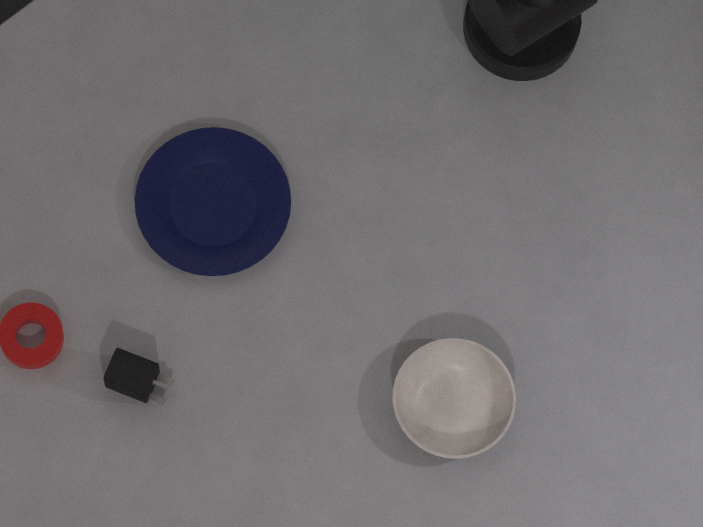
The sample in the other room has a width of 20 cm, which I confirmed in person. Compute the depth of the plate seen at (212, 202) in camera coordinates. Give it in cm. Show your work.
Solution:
Real size: about 16.4 cm
Edge pixels: (135, 201), (290, 201)
Size in pixels = 290 - 135 = 155 px
Focal length: about 2390 px
Depth = focal length * real size / size in pixels = 2390 * 16.4 / 155 = 252.9 cm
